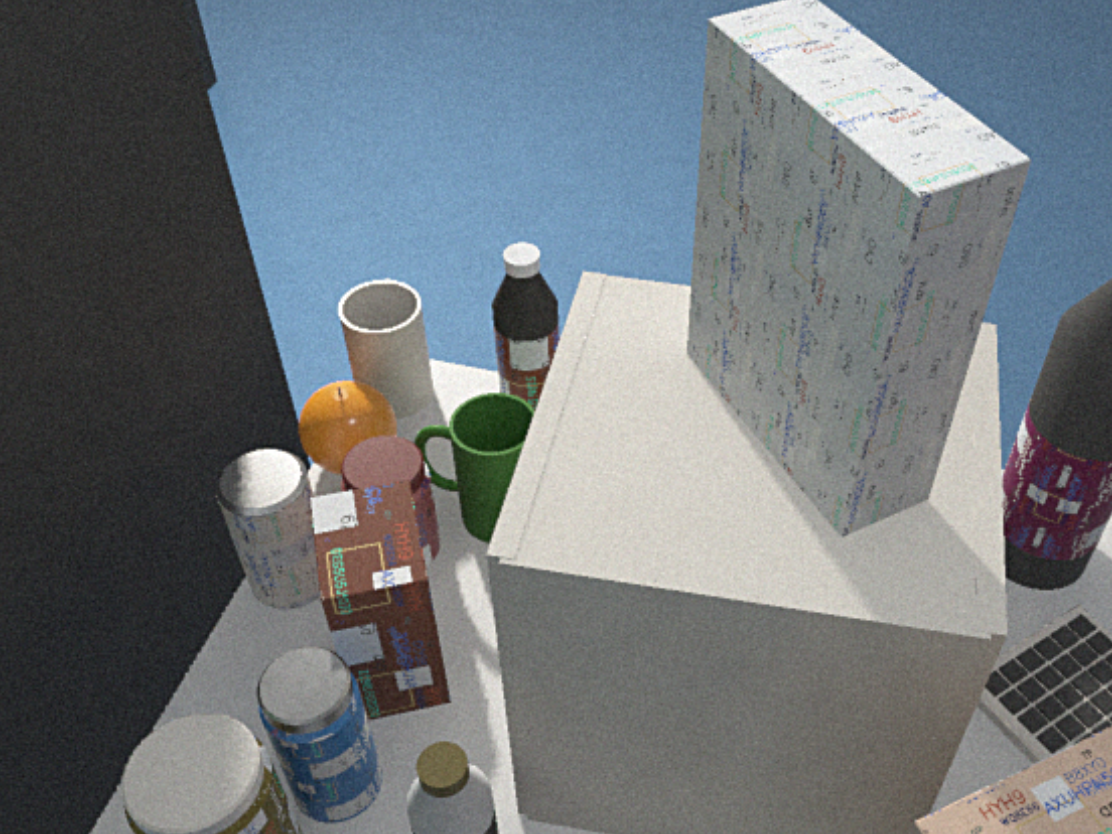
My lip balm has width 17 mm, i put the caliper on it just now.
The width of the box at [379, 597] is 68 mm.
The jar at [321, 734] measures 57 mm across.
